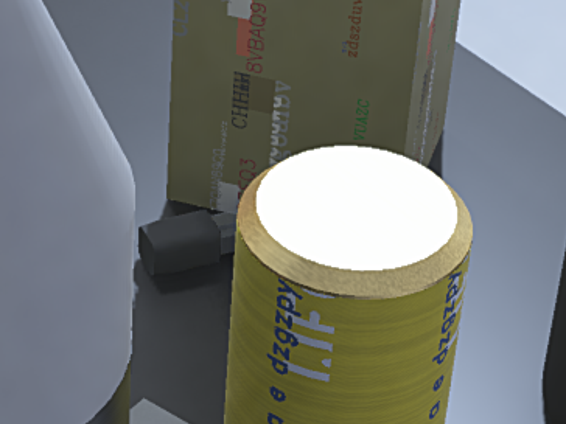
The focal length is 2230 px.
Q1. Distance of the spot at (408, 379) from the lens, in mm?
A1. 501 millimetres.

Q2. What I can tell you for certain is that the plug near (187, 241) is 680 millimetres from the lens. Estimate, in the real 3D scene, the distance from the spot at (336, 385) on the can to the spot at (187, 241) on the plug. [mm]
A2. 190 millimetres.

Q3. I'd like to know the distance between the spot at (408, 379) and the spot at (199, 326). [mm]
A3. 175 millimetres.

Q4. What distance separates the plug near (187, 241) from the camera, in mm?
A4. 680 millimetres.

